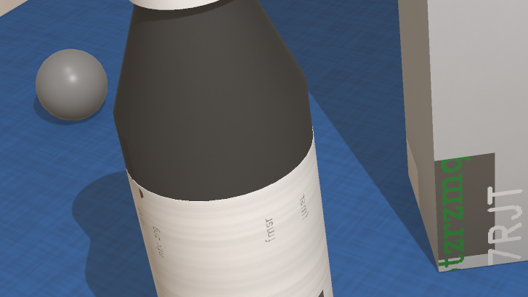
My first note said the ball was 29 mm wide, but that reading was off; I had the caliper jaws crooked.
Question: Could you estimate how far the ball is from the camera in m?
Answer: approximately 0.432 m

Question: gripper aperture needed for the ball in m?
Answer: approximately 0.03 m

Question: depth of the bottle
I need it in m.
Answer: approximately 0.237 m

